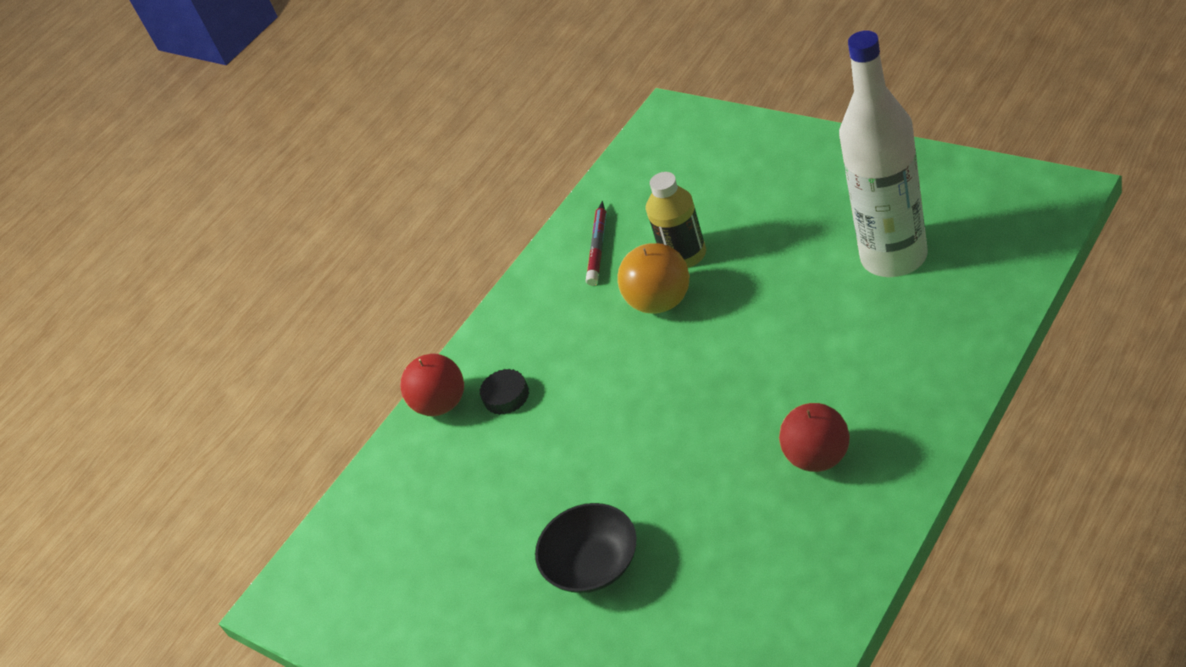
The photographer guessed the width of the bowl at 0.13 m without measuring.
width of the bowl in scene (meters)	0.1
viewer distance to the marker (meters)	1.74
